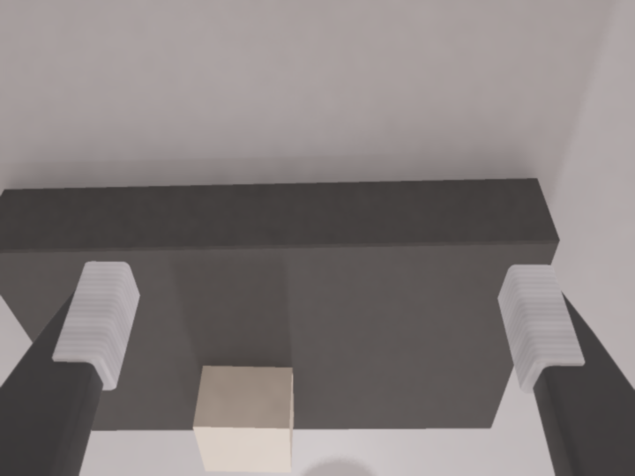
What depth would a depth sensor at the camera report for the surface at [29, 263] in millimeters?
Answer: 198 mm
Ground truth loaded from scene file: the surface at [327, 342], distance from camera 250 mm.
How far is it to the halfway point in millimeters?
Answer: 125 mm
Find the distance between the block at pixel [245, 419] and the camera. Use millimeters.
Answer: 247 mm
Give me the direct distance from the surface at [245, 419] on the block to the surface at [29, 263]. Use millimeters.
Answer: 103 mm
